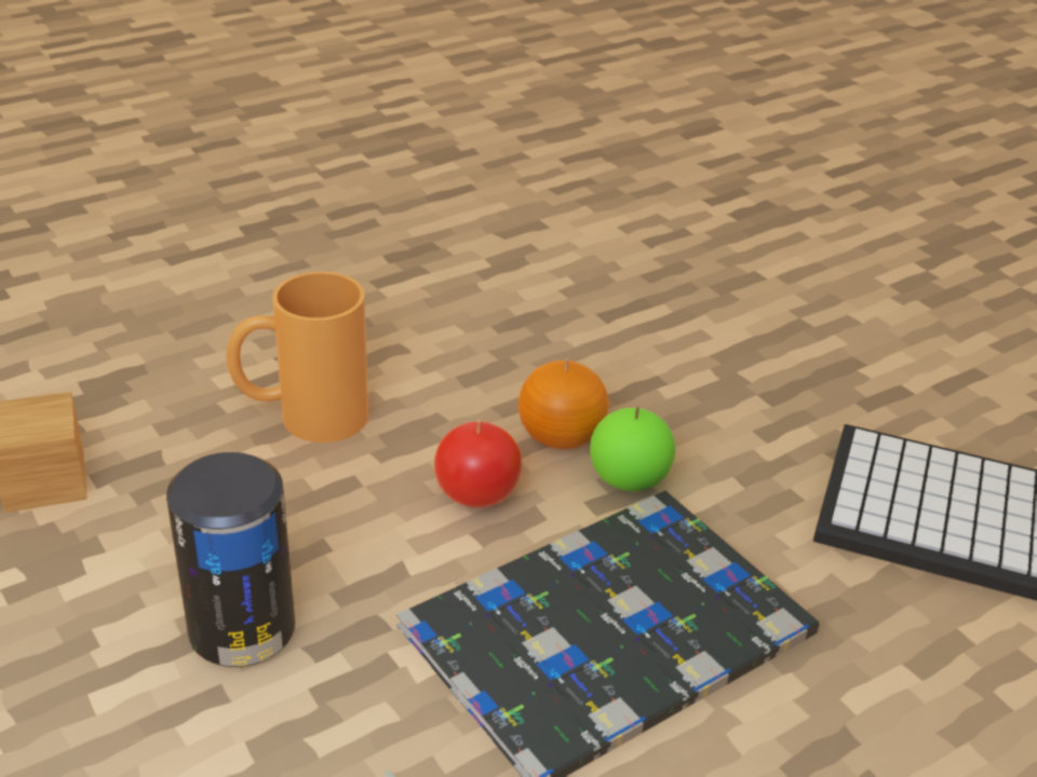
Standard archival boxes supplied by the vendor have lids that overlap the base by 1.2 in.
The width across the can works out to 2.5 in.
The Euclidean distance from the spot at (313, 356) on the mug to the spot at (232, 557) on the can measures 8.8 in.
